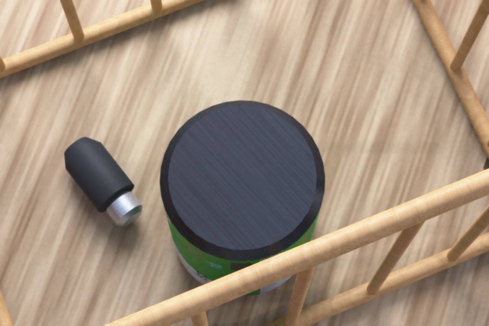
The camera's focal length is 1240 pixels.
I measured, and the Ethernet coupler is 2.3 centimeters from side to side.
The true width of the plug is 2.3 centimeters.
